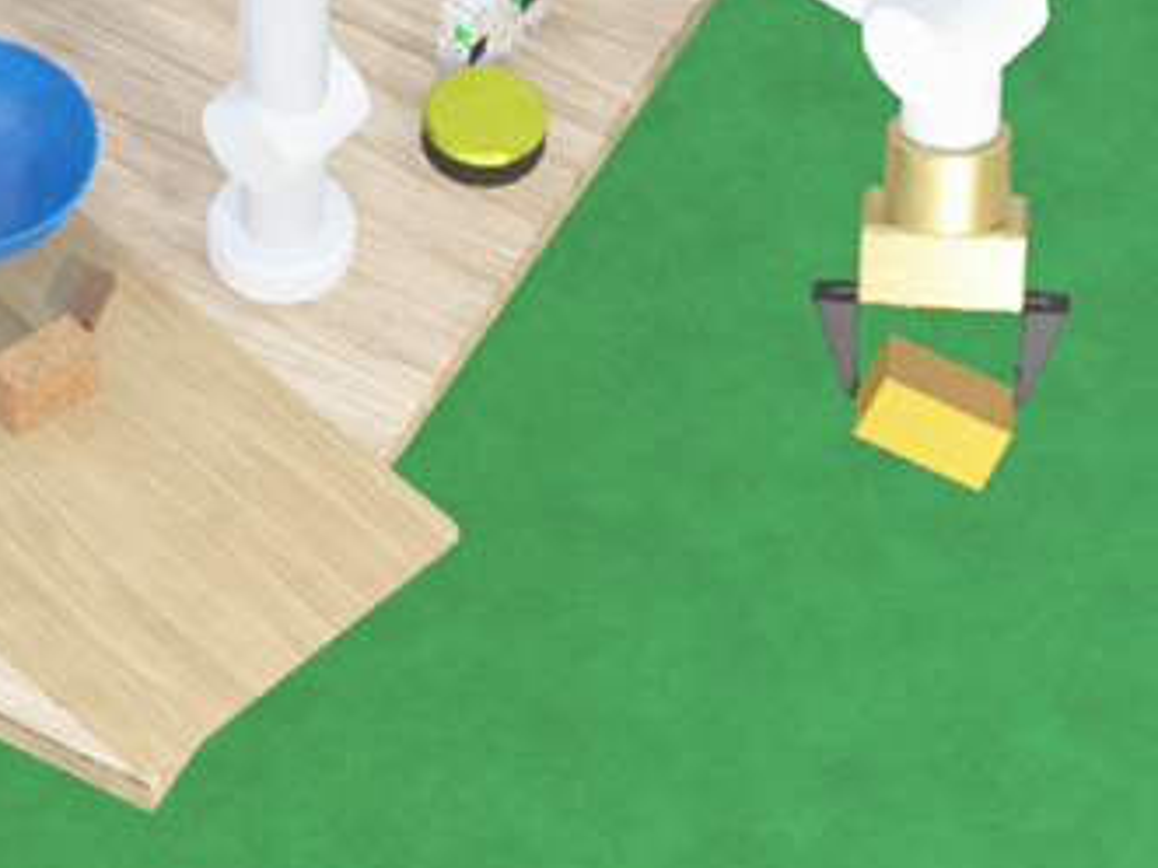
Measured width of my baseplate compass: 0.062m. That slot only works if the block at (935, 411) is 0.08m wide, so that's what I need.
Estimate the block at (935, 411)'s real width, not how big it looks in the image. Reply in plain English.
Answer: Close to 0.09m.
